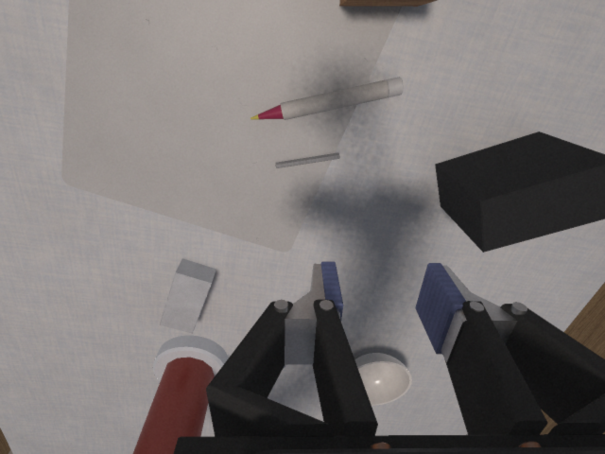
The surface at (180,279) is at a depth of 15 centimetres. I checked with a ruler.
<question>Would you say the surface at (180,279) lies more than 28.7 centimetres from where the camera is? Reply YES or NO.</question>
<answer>NO</answer>
